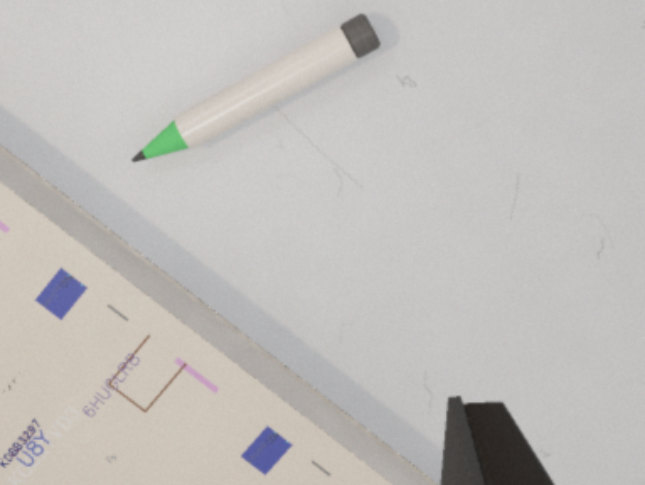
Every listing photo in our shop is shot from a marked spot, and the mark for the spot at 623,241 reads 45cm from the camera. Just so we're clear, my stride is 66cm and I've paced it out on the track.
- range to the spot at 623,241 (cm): 45
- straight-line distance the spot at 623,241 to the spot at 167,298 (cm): 19
